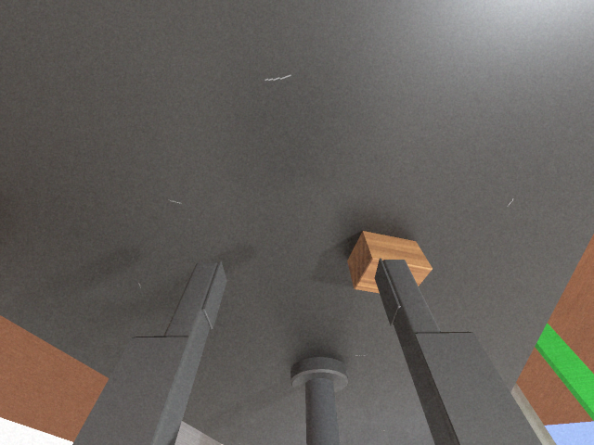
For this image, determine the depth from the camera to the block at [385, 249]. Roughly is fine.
8 inches
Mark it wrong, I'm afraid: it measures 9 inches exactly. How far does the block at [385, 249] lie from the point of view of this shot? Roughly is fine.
9 inches
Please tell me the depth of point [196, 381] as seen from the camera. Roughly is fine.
18 inches
